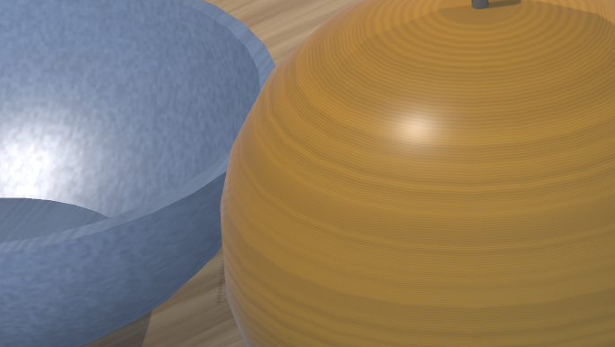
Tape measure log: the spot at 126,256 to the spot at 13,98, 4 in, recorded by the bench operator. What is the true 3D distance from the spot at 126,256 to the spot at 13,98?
Straight-line distance, the spot at 126,256 to the spot at 13,98: 4 in.
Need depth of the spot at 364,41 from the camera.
The depth of the spot at 364,41 is 35.3 in.
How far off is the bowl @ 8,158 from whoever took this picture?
The depth of the bowl @ 8,158 is 40.6 in.
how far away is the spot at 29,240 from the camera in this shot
Seen from the camera, the spot at 29,240 lies at a depth of 36.7 in.
